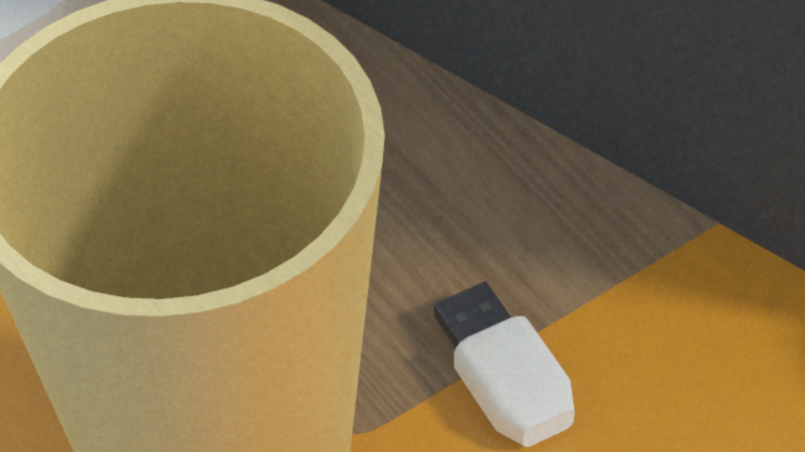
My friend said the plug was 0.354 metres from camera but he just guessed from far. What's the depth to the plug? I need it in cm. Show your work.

Actual span ~ 1.7 cm
Opposite edges: (468, 387), (541, 339)
Span in pixels = sqrt((541 - 468)**2 + (387 - 339)**2) = 87 px
Focal length ~ 2140 px
Distance from the camera = focal length * actual span / span in pixels = 2140 * 1.7 / 87 = 41.8 cm
